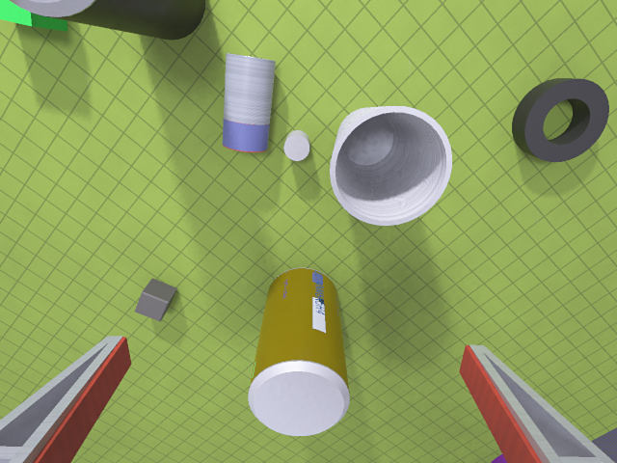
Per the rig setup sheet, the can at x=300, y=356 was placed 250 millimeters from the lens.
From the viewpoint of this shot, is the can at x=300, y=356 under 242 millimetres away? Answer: No
